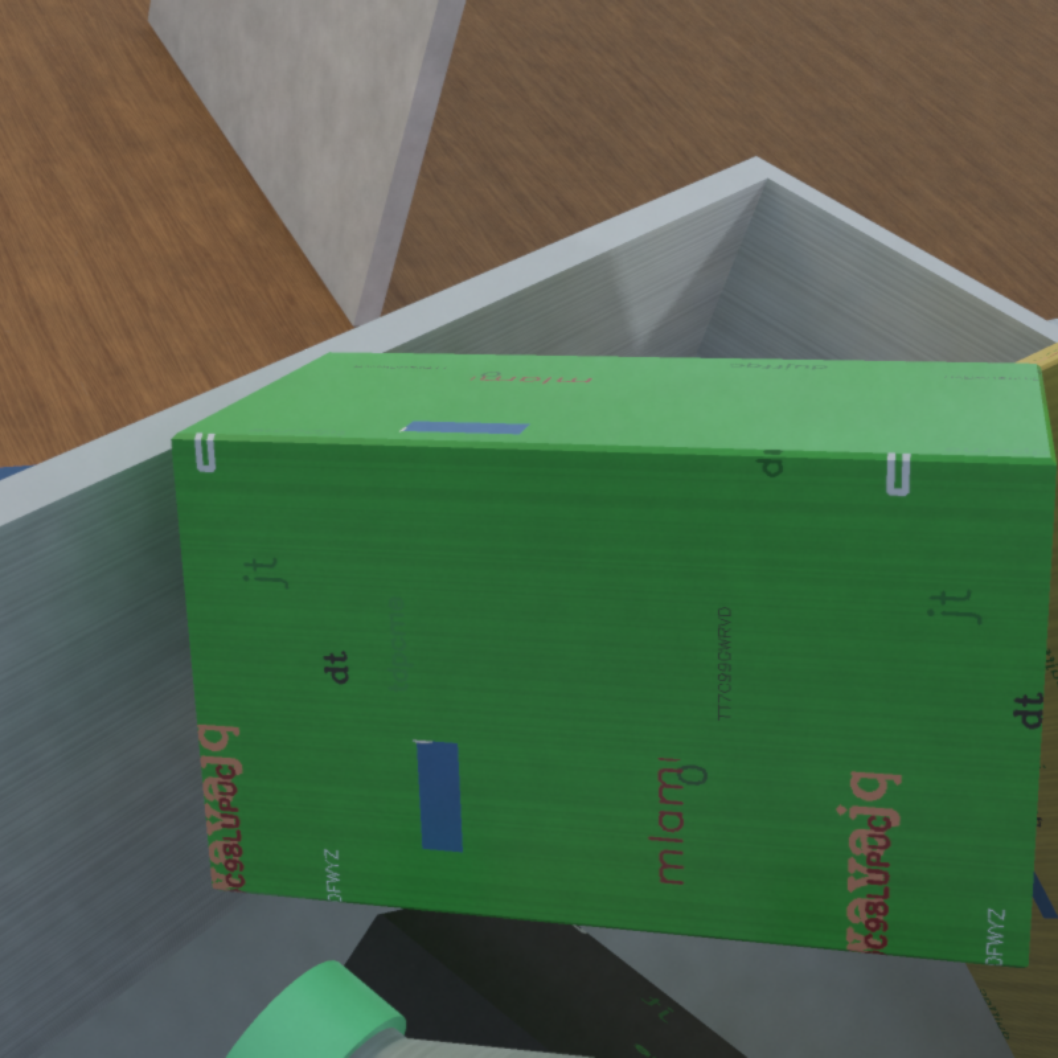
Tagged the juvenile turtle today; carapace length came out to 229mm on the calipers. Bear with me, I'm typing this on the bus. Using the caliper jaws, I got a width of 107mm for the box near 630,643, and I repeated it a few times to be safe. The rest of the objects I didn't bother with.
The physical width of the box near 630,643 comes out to 107mm.
